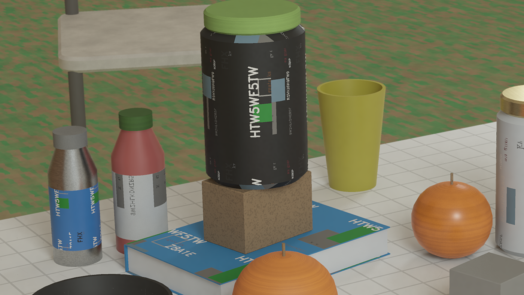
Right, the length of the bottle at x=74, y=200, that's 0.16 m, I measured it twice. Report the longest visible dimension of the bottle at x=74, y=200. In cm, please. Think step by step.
True size = 16.0 cm, as given
Answer: 16.0 cm
